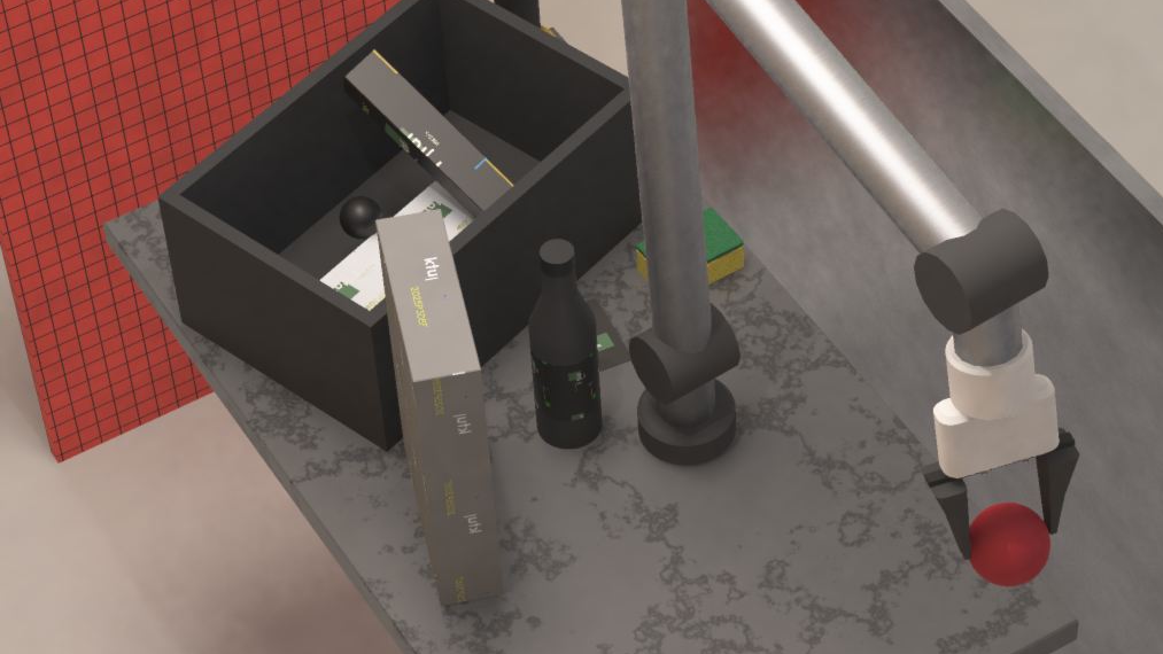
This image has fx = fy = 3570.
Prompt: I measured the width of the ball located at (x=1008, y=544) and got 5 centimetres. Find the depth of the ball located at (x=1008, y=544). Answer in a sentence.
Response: The ball located at (x=1008, y=544) sits 225 centimetres from the camera.

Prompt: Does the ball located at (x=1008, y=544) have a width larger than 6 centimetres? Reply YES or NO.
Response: NO

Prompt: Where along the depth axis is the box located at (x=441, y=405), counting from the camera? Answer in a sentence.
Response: The z-distance from the camera to the box located at (x=441, y=405) is 237 centimetres.

